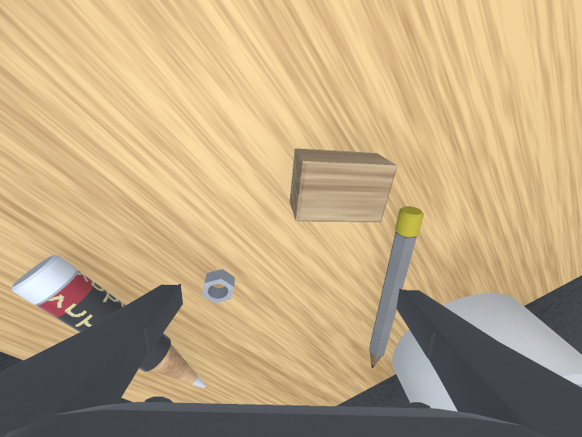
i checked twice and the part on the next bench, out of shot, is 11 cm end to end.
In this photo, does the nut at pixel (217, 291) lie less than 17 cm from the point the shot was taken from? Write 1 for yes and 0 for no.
1
